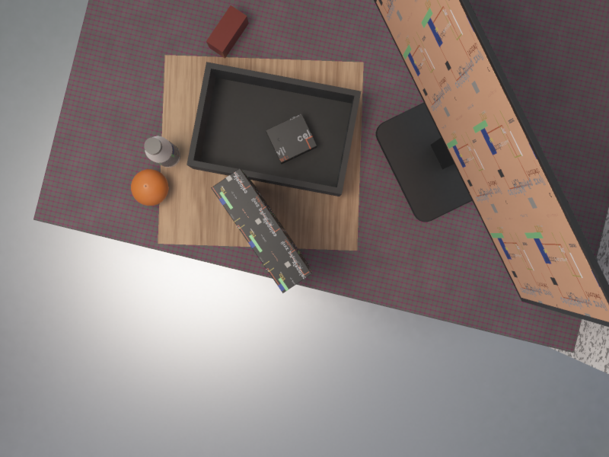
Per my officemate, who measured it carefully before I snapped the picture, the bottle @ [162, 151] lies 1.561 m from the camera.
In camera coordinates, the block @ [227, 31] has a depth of 1.666 m.
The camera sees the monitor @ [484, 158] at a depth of 1.303 m.
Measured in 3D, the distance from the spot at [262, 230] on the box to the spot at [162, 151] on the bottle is 0.385 m.
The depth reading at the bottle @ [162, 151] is 1.561 m.
